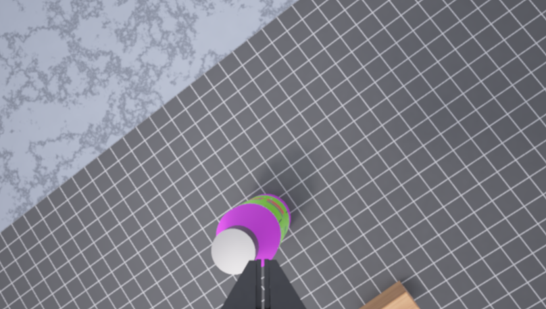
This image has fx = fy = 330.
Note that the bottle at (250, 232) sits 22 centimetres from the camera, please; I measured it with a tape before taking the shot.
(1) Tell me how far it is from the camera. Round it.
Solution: 22 centimetres
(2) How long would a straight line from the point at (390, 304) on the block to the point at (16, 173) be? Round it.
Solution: 168 centimetres
